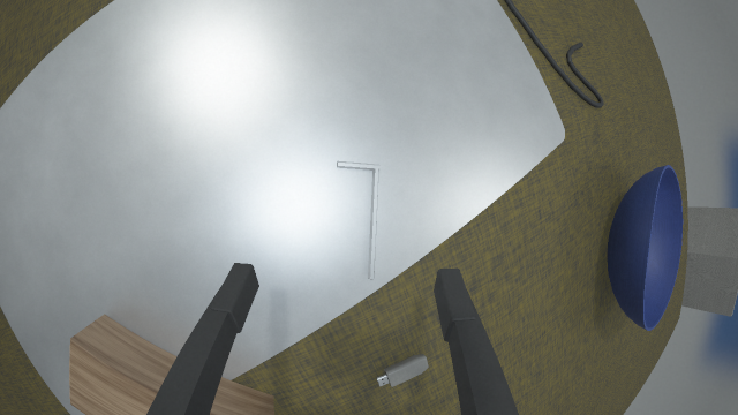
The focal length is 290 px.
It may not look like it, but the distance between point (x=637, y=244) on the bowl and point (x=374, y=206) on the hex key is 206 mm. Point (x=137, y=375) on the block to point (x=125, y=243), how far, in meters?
The direct distance between point (x=137, y=375) on the block and point (x=125, y=243) works out to 0.062 m.

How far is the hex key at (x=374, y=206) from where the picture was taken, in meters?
Seen from the camera, the hex key at (x=374, y=206) lies at a depth of 0.136 m.

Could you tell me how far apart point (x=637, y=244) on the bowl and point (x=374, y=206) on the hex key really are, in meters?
The 3D distance between point (x=637, y=244) on the bowl and point (x=374, y=206) on the hex key comes to 0.206 m.

